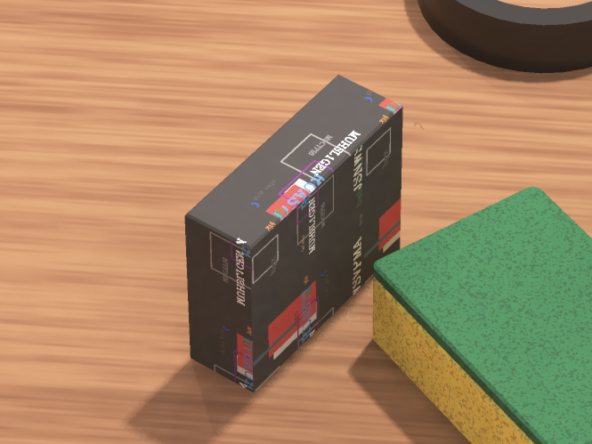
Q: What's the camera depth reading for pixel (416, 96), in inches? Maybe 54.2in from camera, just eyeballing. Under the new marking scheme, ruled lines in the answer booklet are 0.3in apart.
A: About 50.2in
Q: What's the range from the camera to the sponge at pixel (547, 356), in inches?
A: About 44.4in
